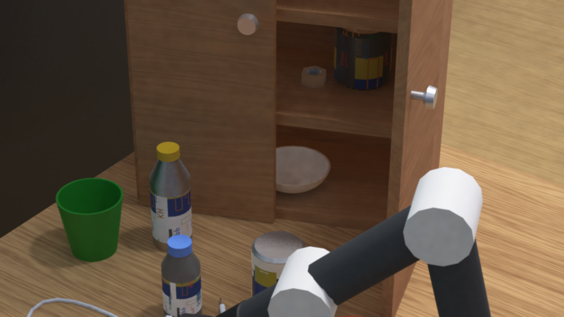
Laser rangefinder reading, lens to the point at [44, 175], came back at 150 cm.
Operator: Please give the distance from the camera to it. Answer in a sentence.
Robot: The z-distance from the camera to the point at [44, 175] is 150 cm.
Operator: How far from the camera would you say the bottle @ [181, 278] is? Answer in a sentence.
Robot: The bottle @ [181, 278] sits 112 cm from the camera.
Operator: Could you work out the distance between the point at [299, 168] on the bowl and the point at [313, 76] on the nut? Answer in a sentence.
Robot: Between the point at [299, 168] on the bowl and the point at [313, 76] on the nut, the distance is 12 cm.
